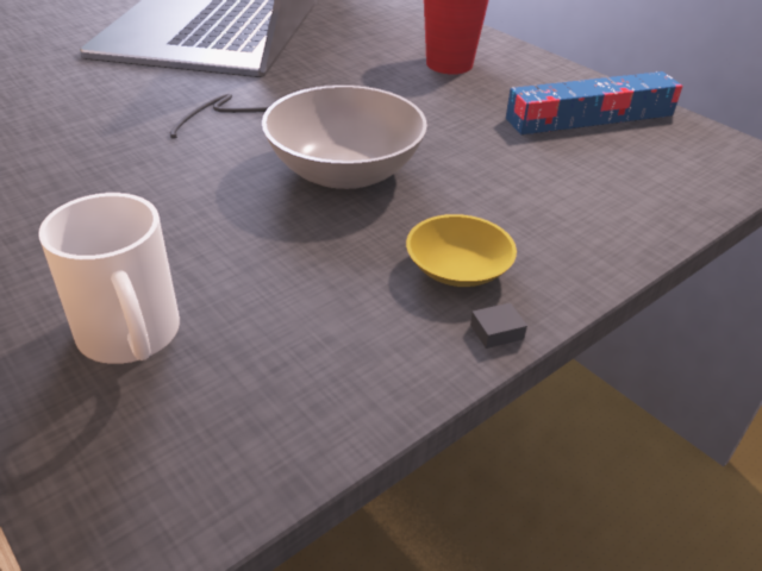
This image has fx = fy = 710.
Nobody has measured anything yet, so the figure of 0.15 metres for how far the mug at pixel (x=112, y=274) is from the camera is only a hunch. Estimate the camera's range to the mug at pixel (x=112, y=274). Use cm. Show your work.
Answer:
Physical size ≈ 7.1 cm
Edges: (57, 290), (168, 266)
Apparent size = sqrt((168 - 57)^2 + (290 - 266)^2) = 114 px
Distance from the camera = focal length * physical size / apparent size = 710 * 7.1 / 114 = 44.2 cm
